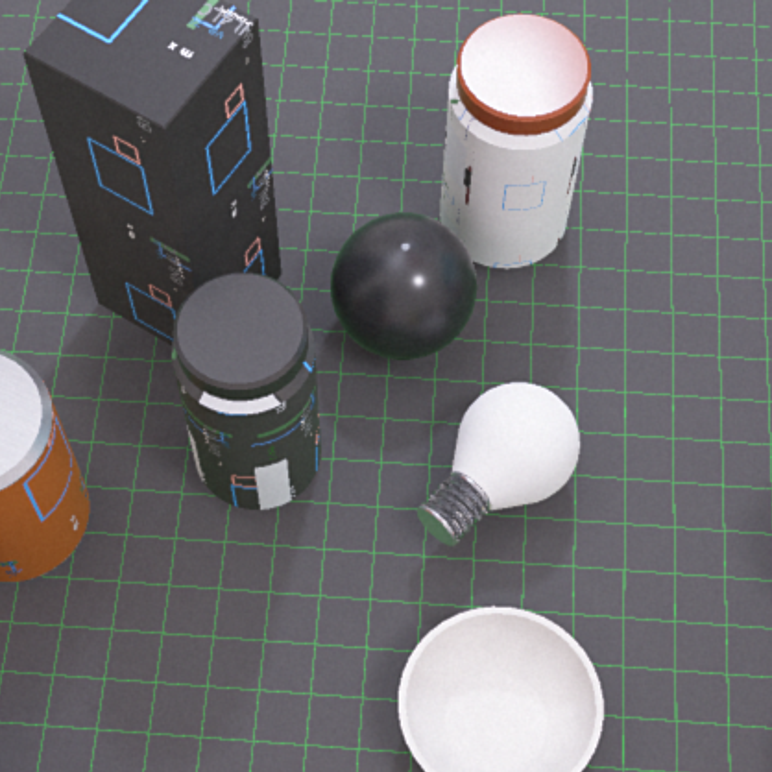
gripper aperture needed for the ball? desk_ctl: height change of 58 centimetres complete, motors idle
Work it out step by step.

Depth: about 77.5 cm
Opposite edges: (352, 337), (454, 235)
Span in pixels = sqrt((454 - 352)^2 + (337 - 235)^2) = 144 px
Focal length: about 1570 px
True span = depth * span in pixels / focal length = 77.5 * 144 / 1570 = 7.1 cm
